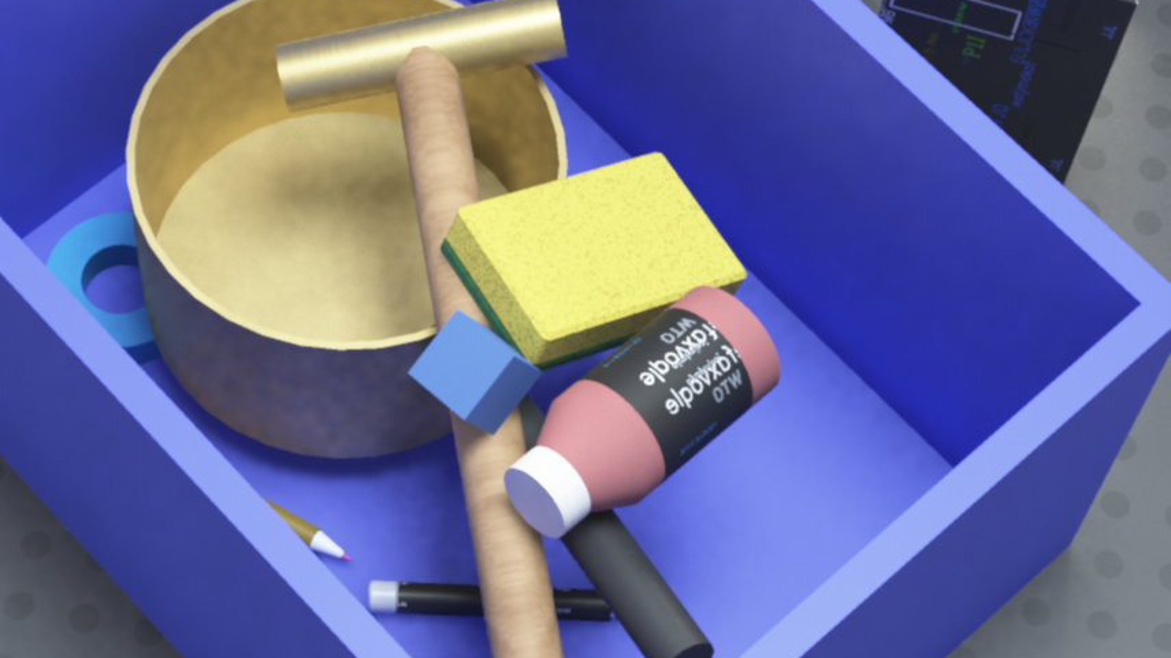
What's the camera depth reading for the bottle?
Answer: 1115mm
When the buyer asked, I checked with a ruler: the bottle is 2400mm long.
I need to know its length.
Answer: About 110mm, going by the photo. Is 2400mm a typo?
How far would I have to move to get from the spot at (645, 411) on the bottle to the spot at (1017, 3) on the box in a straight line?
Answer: 240mm
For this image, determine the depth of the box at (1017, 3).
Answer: 1227mm
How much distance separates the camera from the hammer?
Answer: 1195mm
